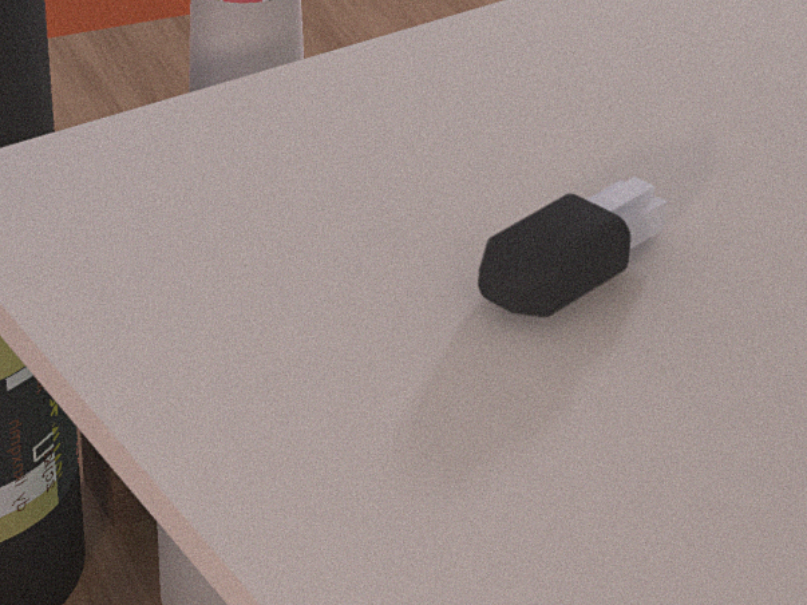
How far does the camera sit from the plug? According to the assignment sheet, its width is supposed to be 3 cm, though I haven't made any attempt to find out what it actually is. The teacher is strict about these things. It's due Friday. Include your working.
Actual size ~ 1.9 cm
Endpoints: (549, 205), (596, 287)
Size in the image = sqrt((596 - 549)**2 + (287 - 205)**2) = 95 px
Focal length ~ 2110 px
Depth = focal length * actual size / size in the image = 2110 * 1.9 / 95 = 42.2 cm
